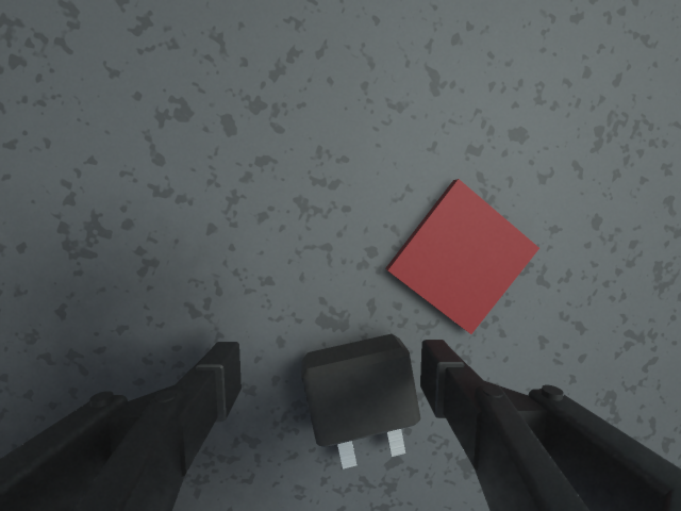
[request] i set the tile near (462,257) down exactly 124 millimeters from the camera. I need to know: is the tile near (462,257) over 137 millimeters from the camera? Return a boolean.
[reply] false
